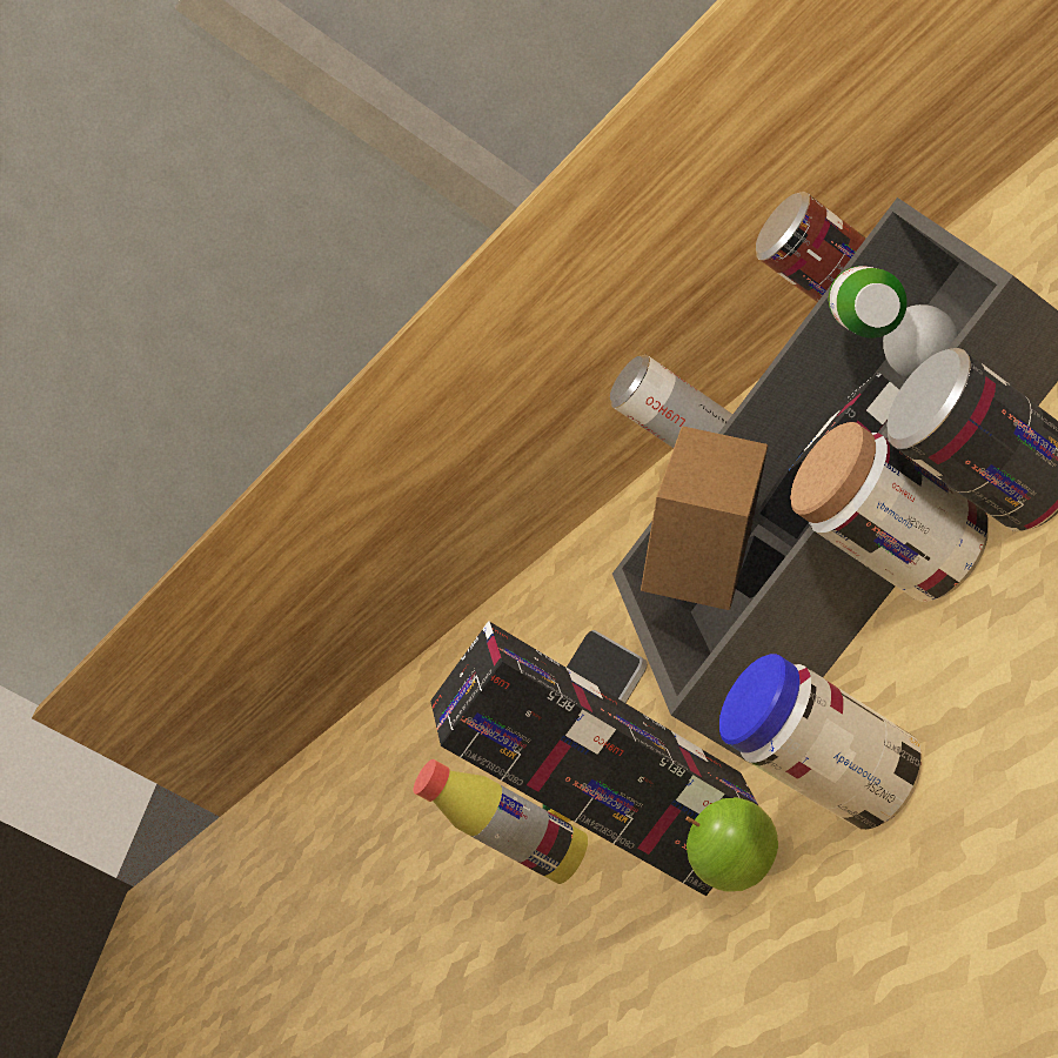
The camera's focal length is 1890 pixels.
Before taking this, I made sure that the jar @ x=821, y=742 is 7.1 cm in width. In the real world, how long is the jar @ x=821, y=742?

13.9 cm

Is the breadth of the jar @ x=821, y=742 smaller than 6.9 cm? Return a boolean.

False

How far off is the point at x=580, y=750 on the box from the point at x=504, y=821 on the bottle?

27 cm

